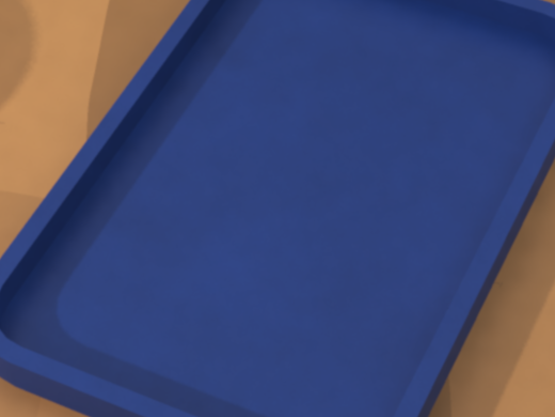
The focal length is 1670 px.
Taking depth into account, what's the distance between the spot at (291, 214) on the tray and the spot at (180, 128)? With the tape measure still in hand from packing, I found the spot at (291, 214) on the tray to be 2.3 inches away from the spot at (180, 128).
2.3 inches
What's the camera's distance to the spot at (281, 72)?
24.8 inches
